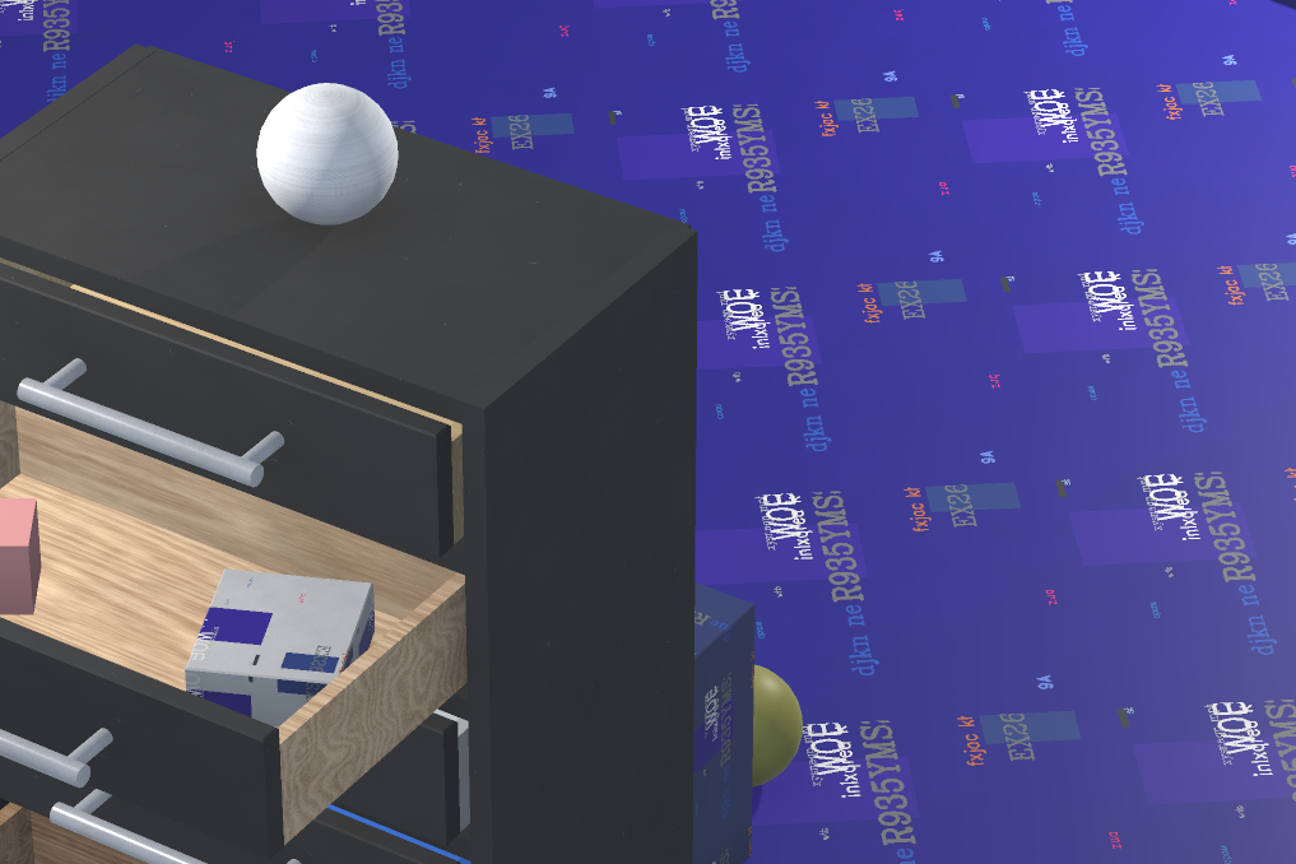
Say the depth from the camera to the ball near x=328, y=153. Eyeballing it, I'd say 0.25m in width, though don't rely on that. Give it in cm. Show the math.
Actual size ~ 6.5 cm
Edges: (258, 154), (396, 154)
Size in pixels = 396 - 258 = 138 px
Focal length ~ 5470 px
Distance from the camera = focal length * actual size / size in pixels = 5470 * 6.5 / 138 = 257.6 cm
